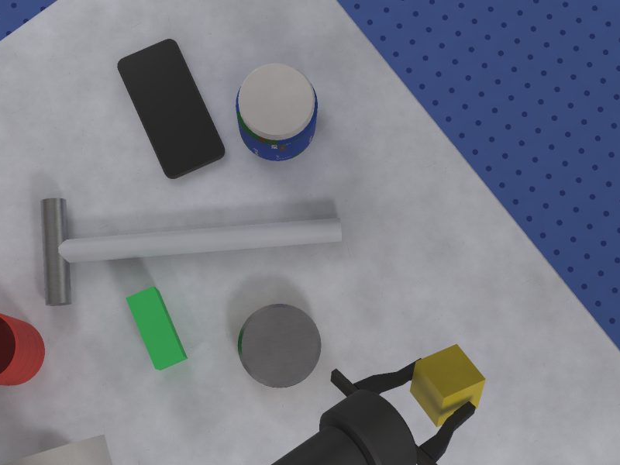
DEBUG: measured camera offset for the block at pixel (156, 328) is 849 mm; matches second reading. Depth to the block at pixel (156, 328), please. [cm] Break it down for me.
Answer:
Distance = 84.9 cm (given)
Answer: 84.9 cm
